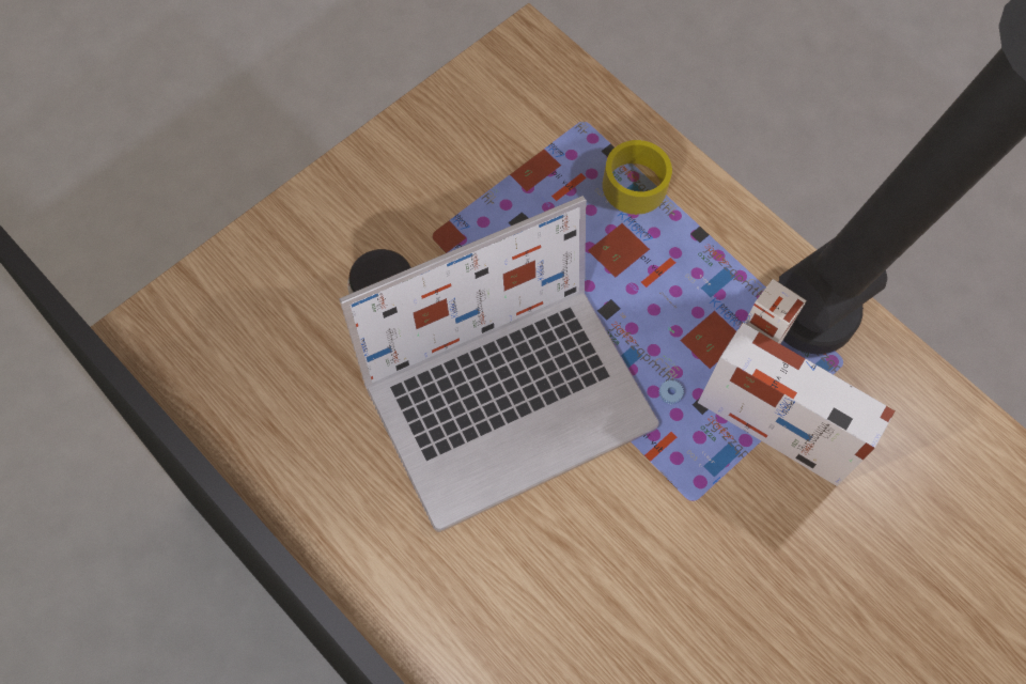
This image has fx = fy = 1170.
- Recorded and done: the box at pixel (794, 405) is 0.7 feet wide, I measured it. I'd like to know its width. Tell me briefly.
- From what you told me, 0.7 feet.
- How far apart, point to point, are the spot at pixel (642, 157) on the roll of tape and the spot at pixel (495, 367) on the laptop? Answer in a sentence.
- I get 1.3 feet.
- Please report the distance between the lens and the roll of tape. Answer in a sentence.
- The depth is 5.7 feet.
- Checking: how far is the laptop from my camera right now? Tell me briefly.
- 5.2 feet.
